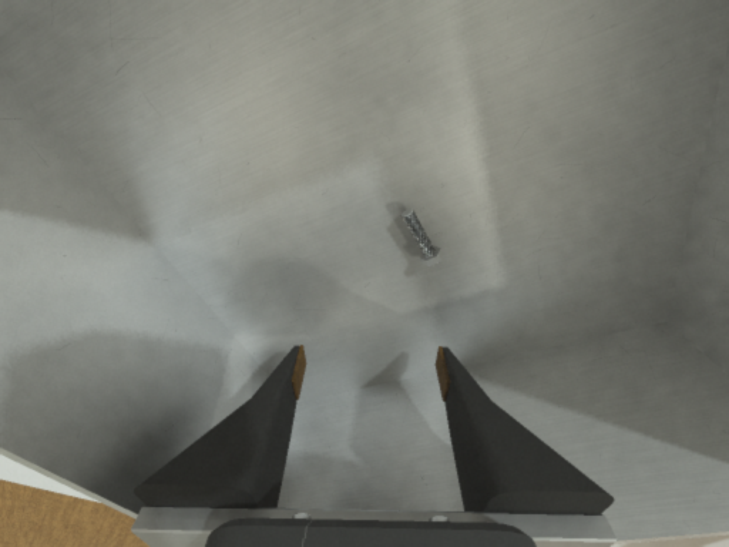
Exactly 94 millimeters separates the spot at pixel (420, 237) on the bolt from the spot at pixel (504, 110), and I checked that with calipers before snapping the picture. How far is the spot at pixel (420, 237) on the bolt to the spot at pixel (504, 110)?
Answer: 94 millimeters.
